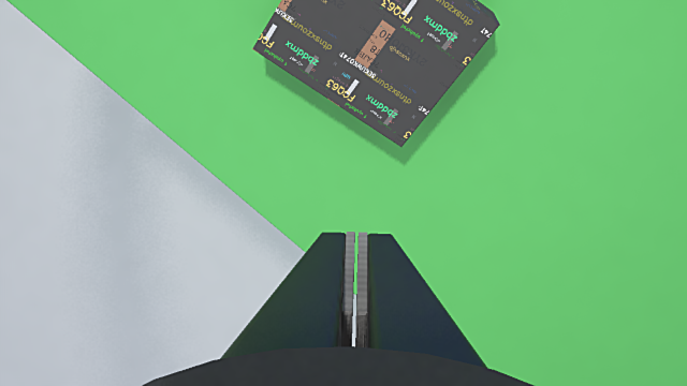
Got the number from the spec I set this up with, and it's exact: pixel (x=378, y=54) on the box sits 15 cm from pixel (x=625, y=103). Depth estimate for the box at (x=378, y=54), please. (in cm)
The camera is 33.2 cm from the box at (x=378, y=54).
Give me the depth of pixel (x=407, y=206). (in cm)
Depth: 40.9 cm.
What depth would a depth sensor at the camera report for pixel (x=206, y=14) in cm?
36 cm.
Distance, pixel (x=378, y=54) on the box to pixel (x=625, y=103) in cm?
15 cm, going by the figure you gave.
